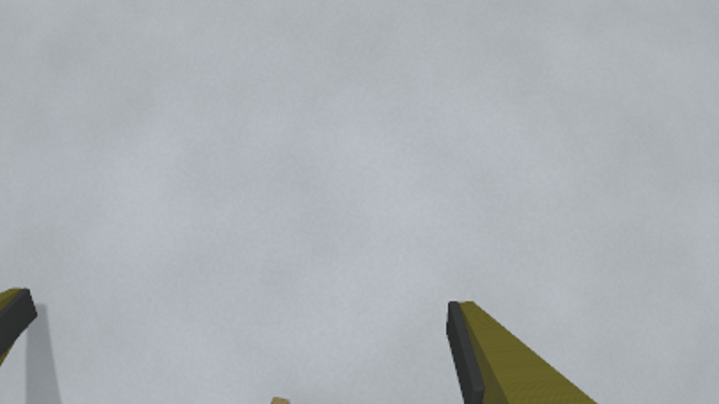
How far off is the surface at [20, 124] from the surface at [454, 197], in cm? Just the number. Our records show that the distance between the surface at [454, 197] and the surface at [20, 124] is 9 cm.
9
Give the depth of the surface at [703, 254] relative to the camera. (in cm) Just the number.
8
